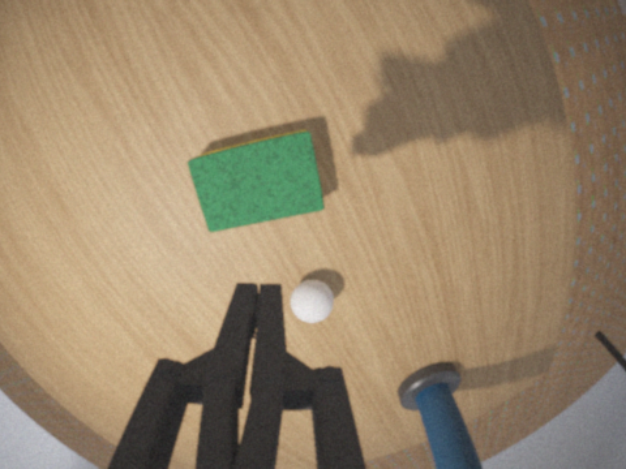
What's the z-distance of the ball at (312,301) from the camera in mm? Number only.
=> 216
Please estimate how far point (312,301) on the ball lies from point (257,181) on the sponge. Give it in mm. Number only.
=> 101
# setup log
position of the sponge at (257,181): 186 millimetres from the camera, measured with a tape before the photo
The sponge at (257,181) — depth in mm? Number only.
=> 186
